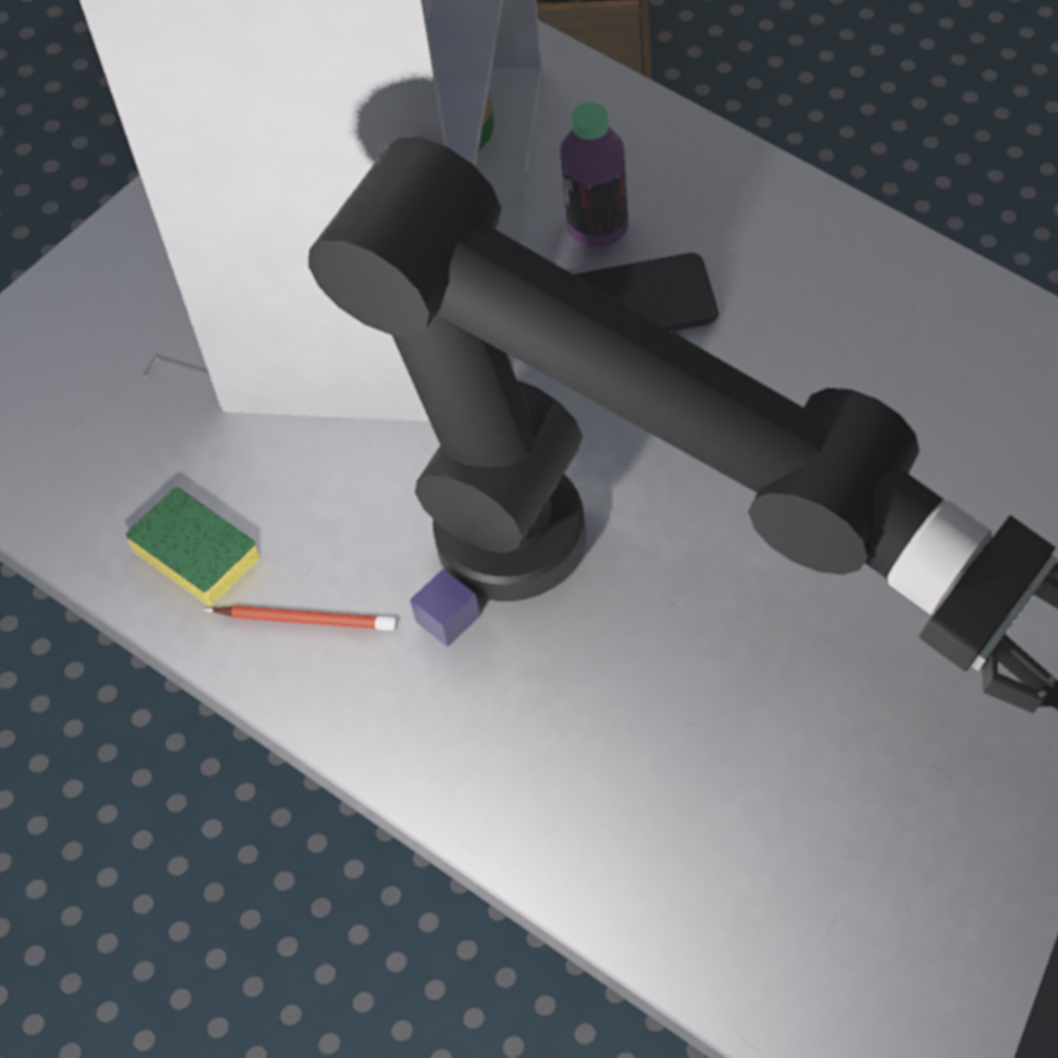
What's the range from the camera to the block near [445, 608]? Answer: 5.2 ft
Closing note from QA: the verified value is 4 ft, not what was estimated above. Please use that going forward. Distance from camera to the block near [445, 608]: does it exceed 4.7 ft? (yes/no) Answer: No
